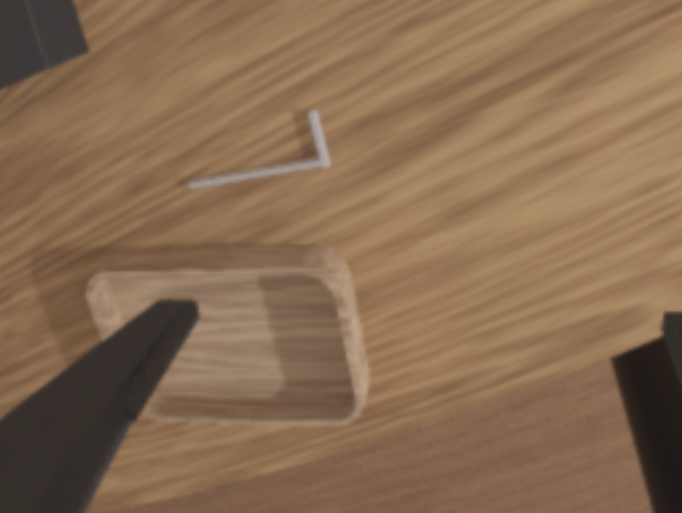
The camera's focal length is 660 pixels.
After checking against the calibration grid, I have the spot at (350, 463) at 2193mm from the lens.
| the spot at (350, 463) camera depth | 2193mm |
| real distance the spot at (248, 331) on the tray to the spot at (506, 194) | 220mm |
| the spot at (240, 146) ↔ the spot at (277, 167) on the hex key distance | 30mm |
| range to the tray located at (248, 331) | 504mm |
